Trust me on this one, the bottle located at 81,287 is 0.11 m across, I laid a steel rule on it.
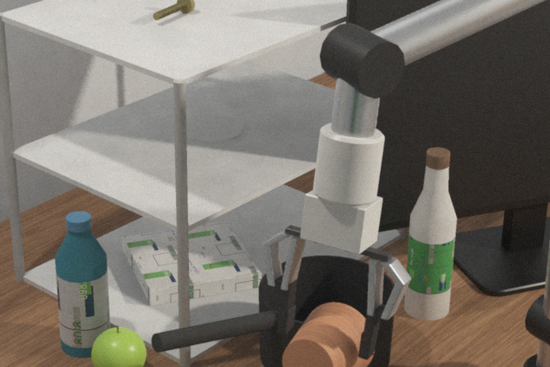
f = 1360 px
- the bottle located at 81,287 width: 0.11 m.
